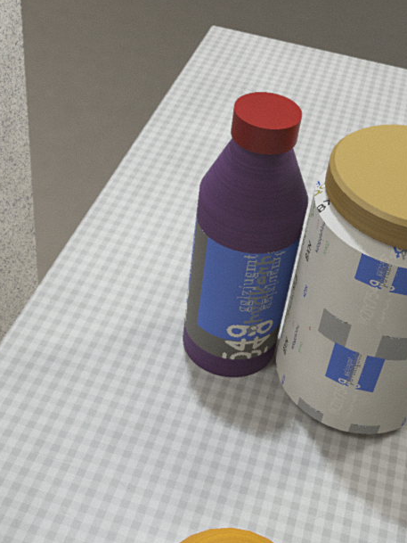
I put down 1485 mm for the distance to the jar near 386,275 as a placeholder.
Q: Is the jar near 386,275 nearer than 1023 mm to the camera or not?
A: yes
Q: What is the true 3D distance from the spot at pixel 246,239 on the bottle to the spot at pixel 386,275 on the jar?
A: 66 mm
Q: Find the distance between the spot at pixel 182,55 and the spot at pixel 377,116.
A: 1893 mm
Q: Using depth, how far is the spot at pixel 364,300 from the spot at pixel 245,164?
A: 78 mm
